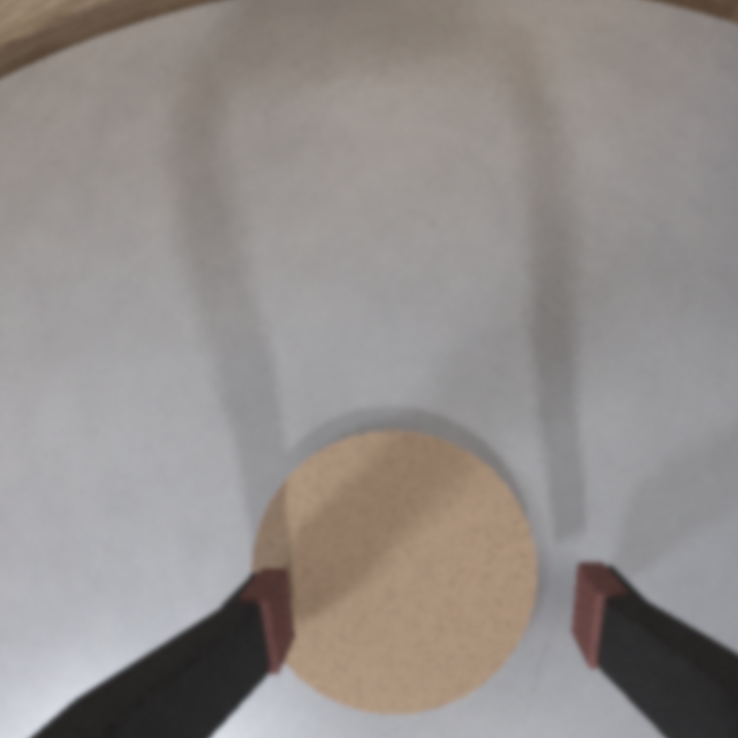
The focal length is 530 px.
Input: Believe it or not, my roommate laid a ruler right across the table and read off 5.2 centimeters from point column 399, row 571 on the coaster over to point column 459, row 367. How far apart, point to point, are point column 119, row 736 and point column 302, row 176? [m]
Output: About 0.145 m.
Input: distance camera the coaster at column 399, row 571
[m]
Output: About 0.115 m.
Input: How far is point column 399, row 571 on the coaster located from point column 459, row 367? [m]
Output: 0.052 m.
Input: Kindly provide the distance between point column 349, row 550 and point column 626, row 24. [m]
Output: About 0.224 m.
